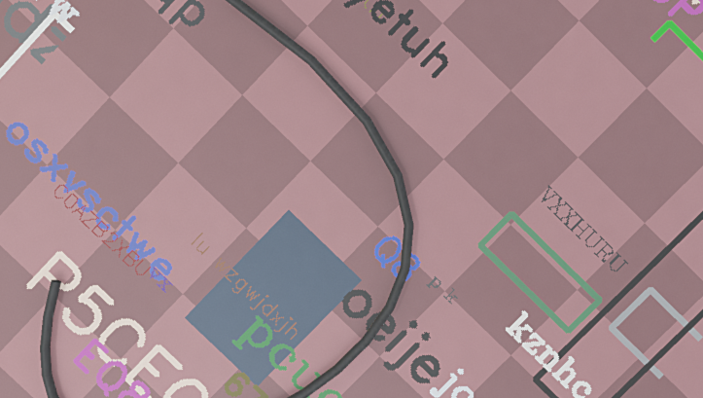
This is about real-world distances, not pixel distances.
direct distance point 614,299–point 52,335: 0.278 metres
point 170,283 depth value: 0.375 metres
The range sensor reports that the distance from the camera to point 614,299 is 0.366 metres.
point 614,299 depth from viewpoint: 0.366 metres
